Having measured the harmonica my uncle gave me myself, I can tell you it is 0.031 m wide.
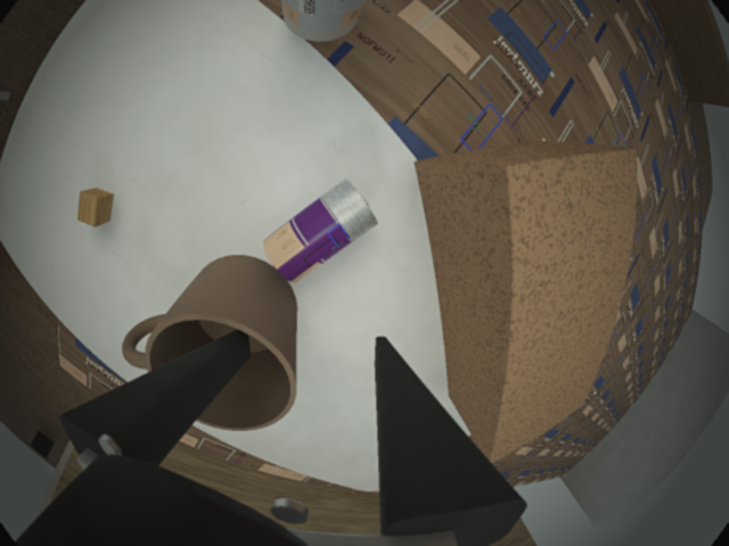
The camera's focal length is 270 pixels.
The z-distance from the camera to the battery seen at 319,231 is 0.143 m.
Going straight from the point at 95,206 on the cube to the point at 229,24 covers 0.146 m.
